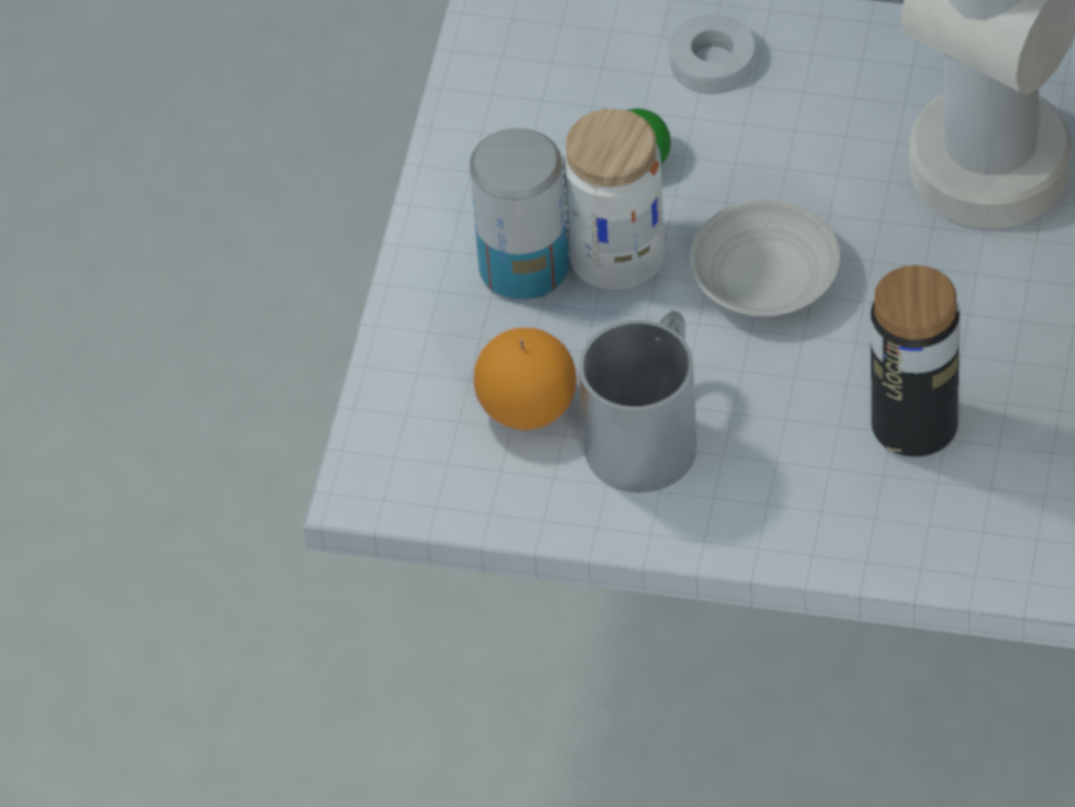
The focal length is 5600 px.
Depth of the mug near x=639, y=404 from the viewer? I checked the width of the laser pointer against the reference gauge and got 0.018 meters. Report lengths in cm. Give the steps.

True span: about 7.7 cm
Edge pixels: (582, 406), (694, 399)
Span in pixels = sqrt((694 - 582)^2 + (406 - 399)^2) = 112 px
Distance from the camera = focal length * true span / span in pixels = 5600 * 7.7 / 112 = 385.0 cm
